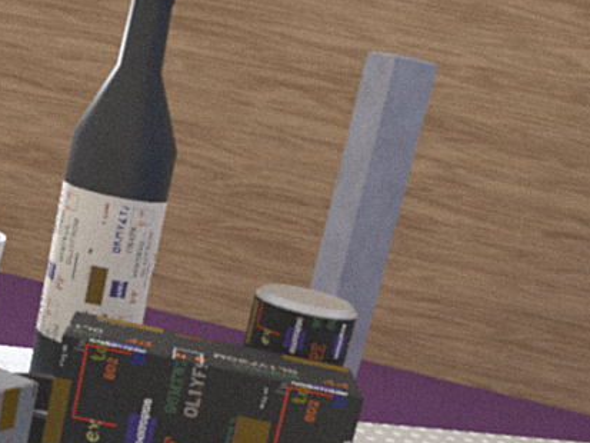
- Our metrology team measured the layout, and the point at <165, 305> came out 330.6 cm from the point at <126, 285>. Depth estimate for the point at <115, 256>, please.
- 77.9 cm.
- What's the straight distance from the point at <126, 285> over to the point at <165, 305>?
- 330.6 cm.
